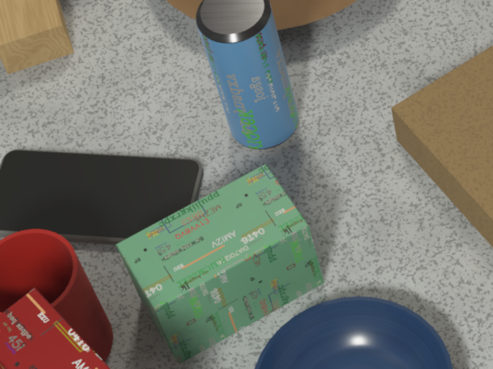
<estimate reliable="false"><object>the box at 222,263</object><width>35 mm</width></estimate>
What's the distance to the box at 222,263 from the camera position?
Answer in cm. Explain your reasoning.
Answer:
Physical span ≈ 12.1 cm
Edge pixels: (144, 305), (302, 217)
Span in pixels = √((302 - 144)² + (305 - 217)²) = 181 px
Focal length ≈ 1640 px
Distance from the camera = focal length × physical span / span in pixels = 1640 × 12.1 / 181 = 109.6 cm
